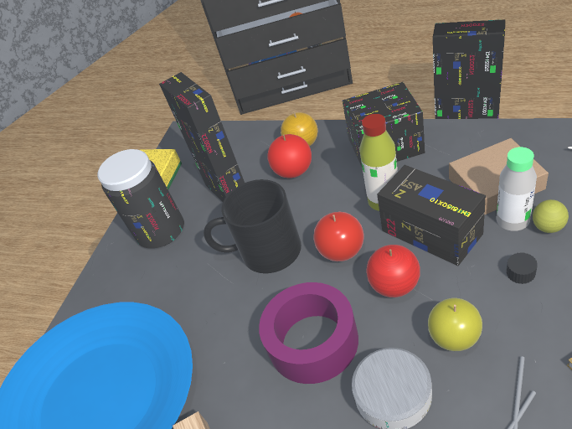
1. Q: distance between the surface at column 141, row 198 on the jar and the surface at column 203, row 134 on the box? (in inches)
roughly 4.8in
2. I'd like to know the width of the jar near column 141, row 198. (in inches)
roughly 2.9in
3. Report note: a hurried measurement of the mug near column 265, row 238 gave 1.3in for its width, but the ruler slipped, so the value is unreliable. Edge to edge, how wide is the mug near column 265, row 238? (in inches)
roughly 4.9in
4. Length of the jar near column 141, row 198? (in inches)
roughly 5.8in
